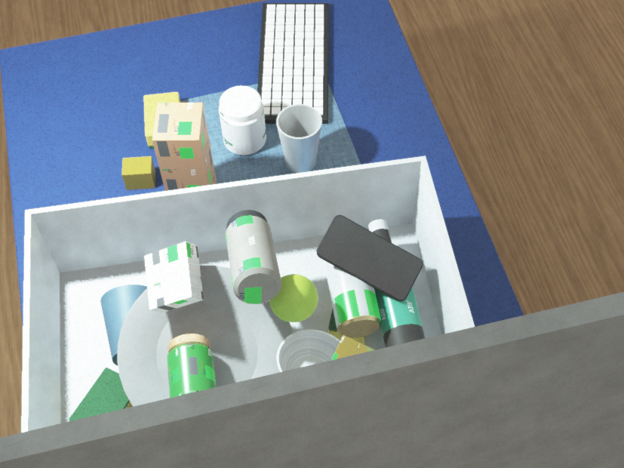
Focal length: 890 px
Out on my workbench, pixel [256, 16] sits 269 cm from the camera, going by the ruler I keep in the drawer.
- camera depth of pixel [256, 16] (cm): 269
